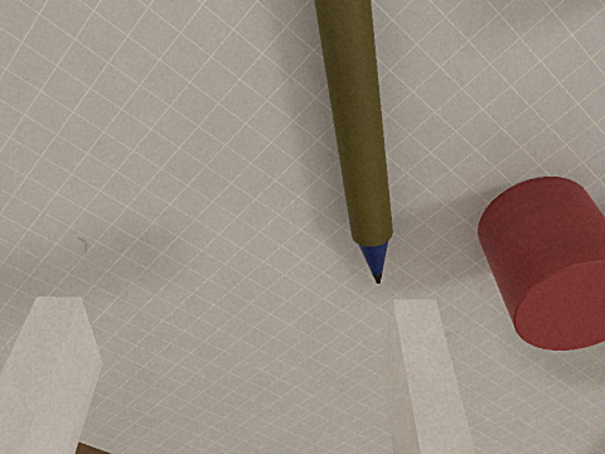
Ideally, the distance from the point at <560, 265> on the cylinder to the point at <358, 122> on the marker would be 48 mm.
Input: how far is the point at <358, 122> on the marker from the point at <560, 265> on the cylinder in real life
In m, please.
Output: Approximately 0.061 m.
